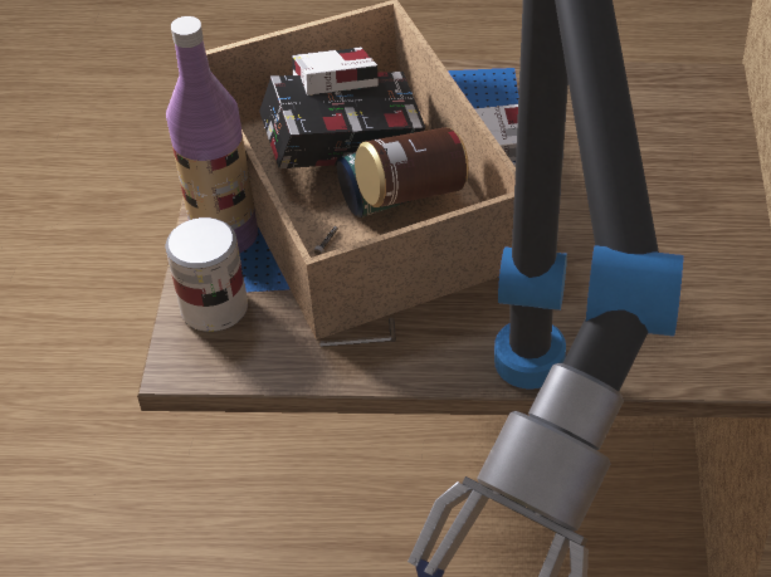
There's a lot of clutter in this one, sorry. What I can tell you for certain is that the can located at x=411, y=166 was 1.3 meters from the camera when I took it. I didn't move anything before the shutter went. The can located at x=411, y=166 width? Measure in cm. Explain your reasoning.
Depth = 130.0 cm, as given
Edges: (406, 135), (417, 198)
Span in the image = √((417 - 406)² + (198 - 135)²) = 64 px
Focal length ≈ 1440 px
Actual span = depth × span in the image / focal length = 130.0 × 64 / 1440 = 5.8 cm
